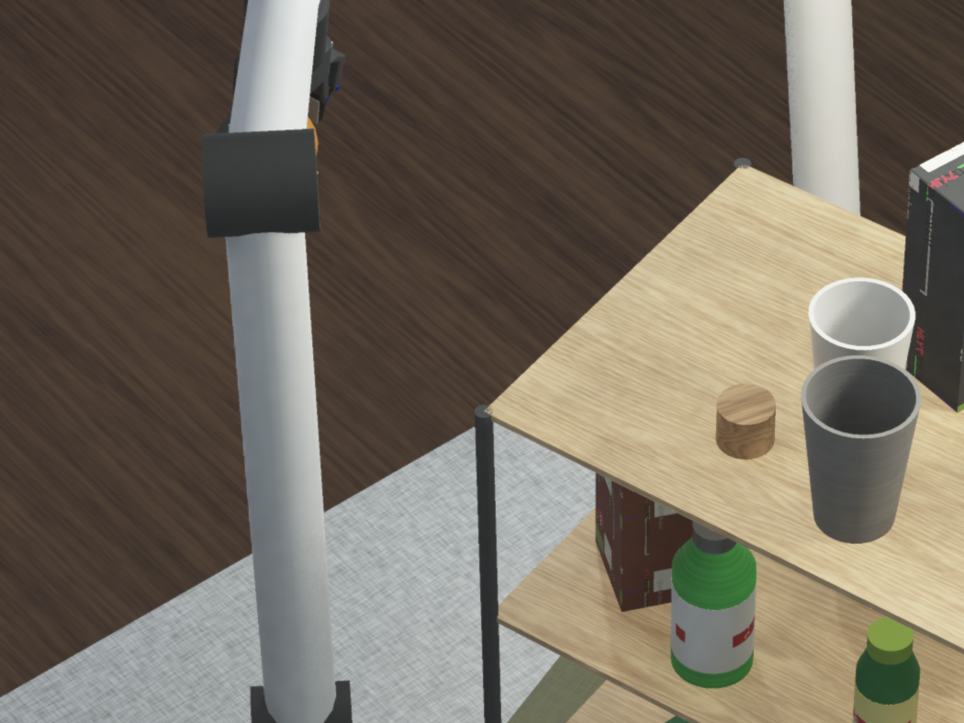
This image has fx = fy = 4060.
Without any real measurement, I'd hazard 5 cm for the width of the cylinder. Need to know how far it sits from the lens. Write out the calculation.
Physical size ≈ 3.8 cm
Edge pixels: (716, 421), (775, 421)
Size in the image = 775 - 716 = 59 px
Distance from the camera = focal length * physical size / size in the image = 4060 * 3.8 / 59 = 261.5 cm
